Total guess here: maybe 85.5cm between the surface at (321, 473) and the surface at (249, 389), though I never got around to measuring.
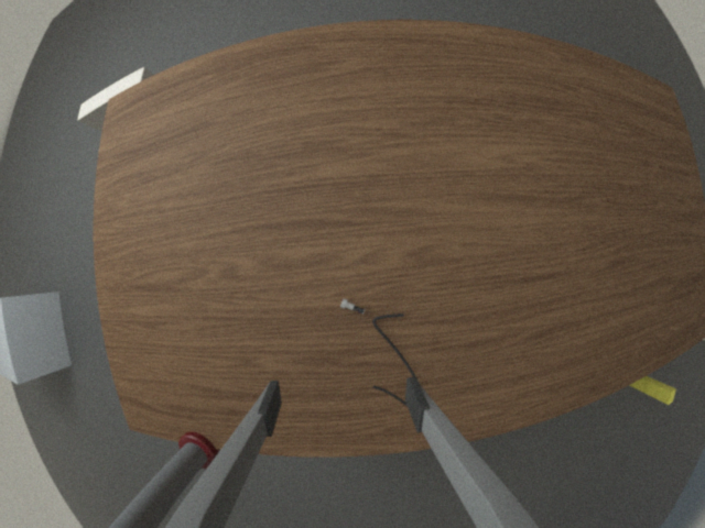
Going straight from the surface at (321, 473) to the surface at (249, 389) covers 126.3cm.
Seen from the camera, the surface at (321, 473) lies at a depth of 130.1cm.
